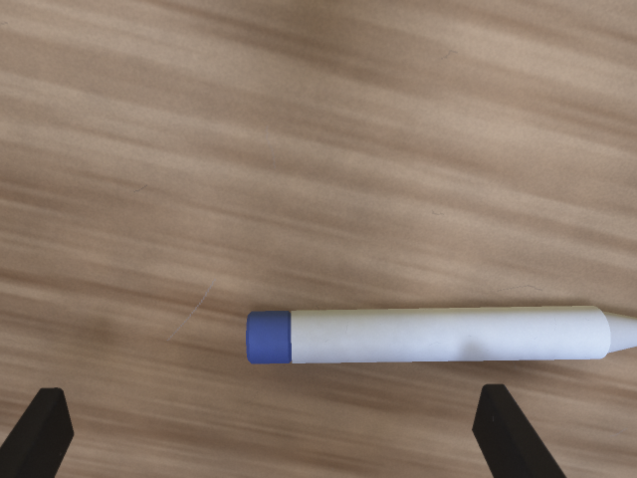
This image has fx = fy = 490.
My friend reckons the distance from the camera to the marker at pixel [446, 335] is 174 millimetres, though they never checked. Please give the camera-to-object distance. I'd estimate 145 millimetres.
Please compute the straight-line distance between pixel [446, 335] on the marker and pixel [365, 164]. Roughly 54 millimetres in a straight line.
